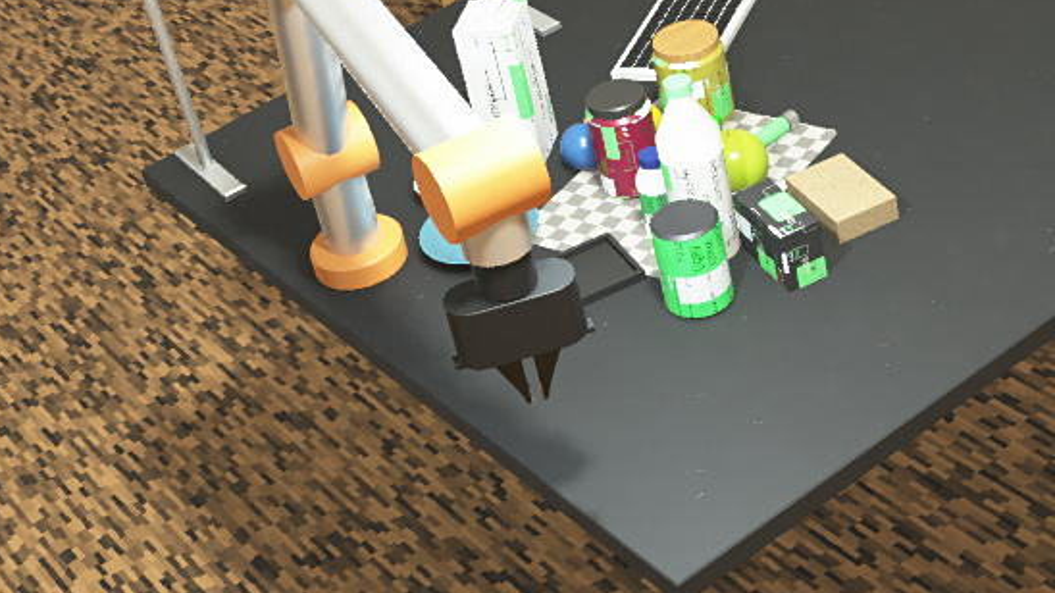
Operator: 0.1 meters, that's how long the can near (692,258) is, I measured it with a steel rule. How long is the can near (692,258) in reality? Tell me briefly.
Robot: 0.1 meters.
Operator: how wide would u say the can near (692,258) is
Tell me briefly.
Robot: 0.06 meters wide.
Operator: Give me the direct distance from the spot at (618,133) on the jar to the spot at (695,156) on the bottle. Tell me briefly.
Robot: 0.14 meters
